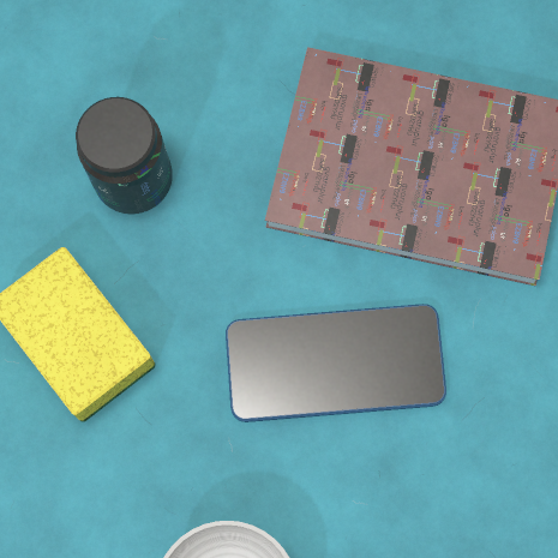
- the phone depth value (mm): 1053
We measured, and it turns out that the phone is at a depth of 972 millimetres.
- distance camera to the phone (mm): 972
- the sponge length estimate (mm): 103
